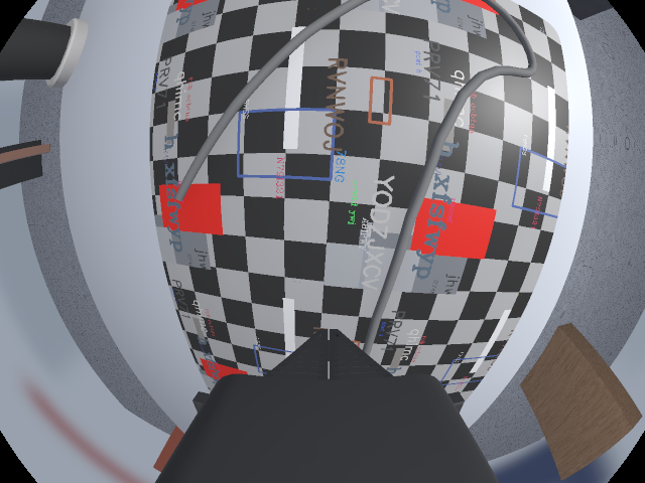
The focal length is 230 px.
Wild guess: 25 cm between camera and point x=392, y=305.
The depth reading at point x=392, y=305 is 14.3 cm.
